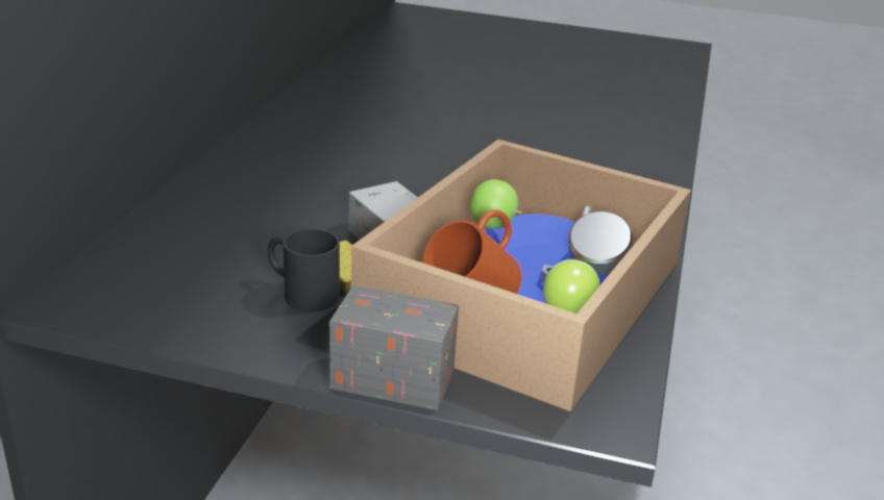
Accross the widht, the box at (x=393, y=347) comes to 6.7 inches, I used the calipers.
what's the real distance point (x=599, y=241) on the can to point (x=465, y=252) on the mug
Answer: 8.4 inches
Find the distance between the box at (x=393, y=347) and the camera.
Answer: 50.2 inches
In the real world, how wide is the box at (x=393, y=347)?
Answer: 6.7 inches
